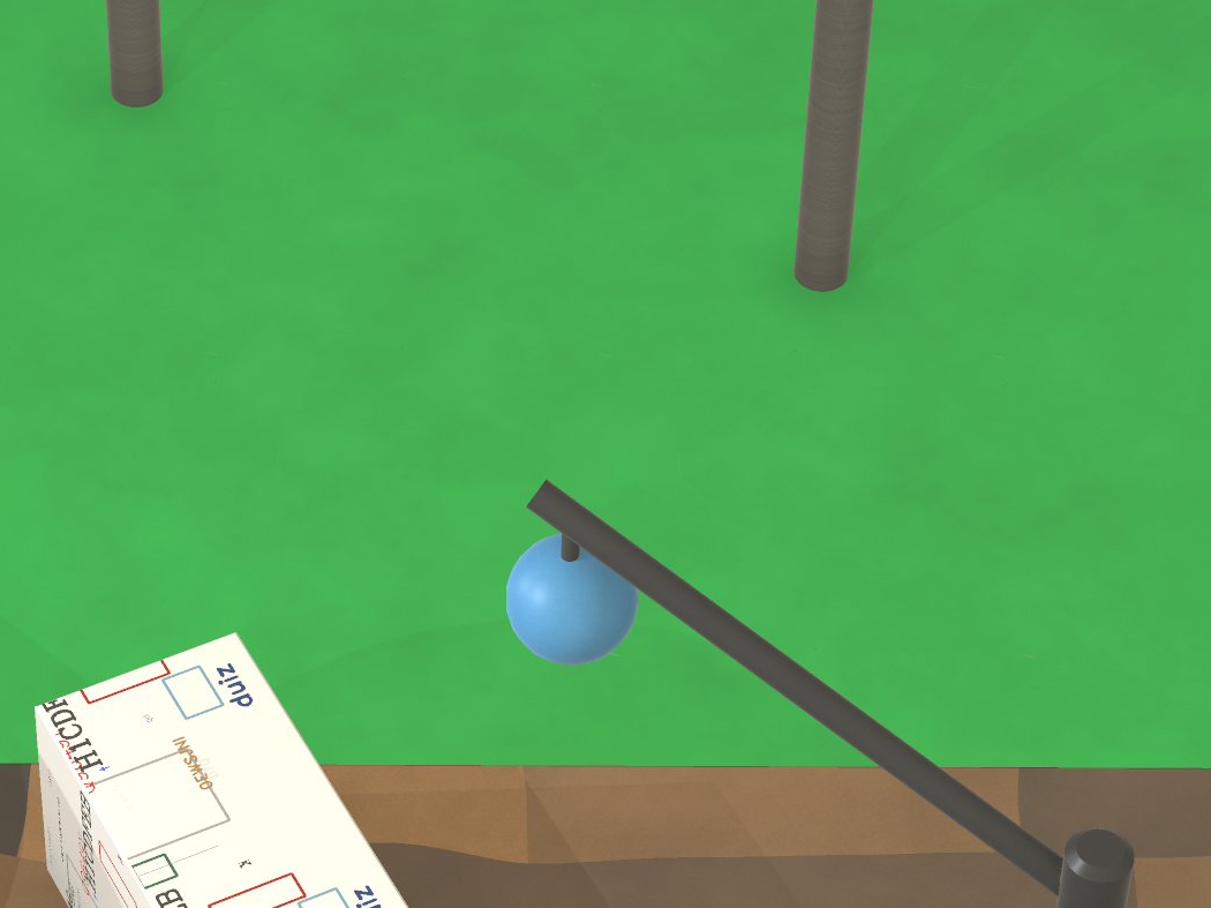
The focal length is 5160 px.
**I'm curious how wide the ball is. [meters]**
0.026 m

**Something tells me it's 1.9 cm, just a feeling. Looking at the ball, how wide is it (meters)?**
0.026 m

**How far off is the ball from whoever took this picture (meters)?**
1.02 m

